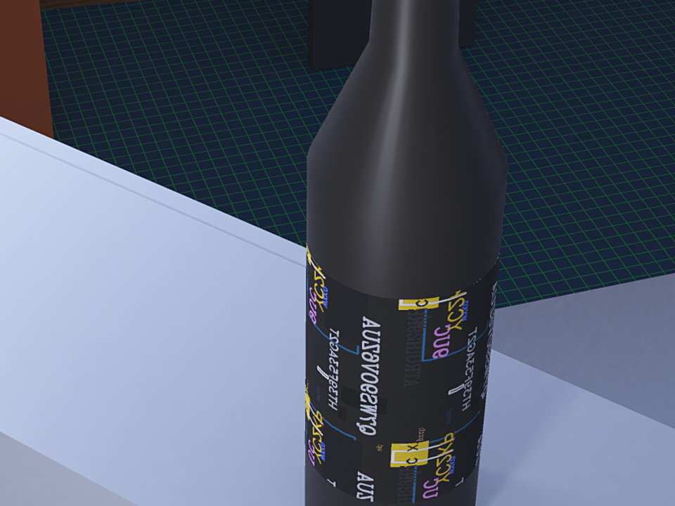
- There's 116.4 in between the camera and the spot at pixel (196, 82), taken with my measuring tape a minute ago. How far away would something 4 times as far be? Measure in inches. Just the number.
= 465.6
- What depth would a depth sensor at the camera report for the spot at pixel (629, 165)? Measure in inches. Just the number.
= 109.4
